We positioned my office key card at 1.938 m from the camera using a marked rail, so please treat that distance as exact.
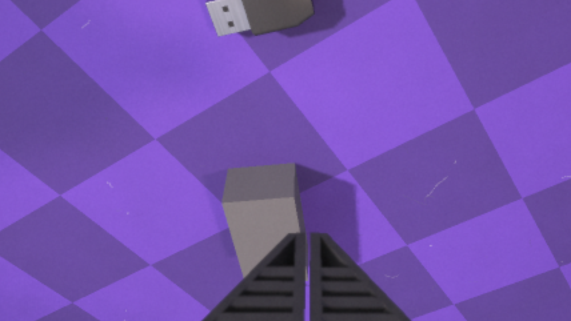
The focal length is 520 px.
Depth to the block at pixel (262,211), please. Close to 0.202 m.
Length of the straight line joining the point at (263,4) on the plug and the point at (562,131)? About 0.127 m.
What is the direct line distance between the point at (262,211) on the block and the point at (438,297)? It's about 0.122 m.
